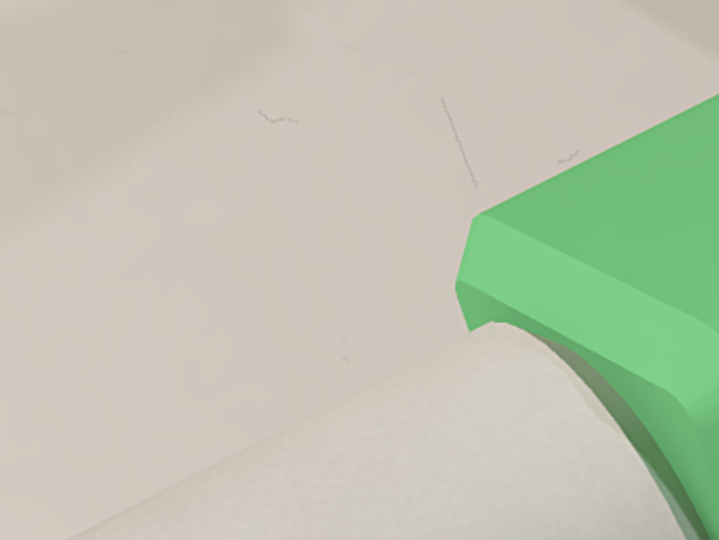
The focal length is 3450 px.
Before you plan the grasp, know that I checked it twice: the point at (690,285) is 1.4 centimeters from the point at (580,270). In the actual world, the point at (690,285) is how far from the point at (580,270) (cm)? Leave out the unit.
1.4

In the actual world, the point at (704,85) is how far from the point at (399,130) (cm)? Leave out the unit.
5.4

